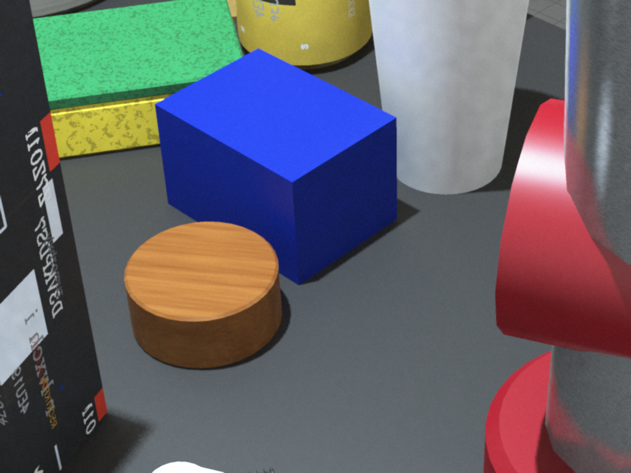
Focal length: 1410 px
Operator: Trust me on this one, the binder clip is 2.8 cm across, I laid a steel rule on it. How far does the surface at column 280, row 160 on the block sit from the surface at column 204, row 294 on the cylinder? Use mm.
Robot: The 3D distance between the surface at column 204, row 294 on the cylinder and the surface at column 280, row 160 on the block comes to 58 millimetres.
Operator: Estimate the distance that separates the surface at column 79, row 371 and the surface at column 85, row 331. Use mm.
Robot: The surface at column 79, row 371 and the surface at column 85, row 331 are 14 millimetres apart.
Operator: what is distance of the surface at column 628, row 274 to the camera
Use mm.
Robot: In camera coordinates, the surface at column 628, row 274 has a depth of 348 millimetres.
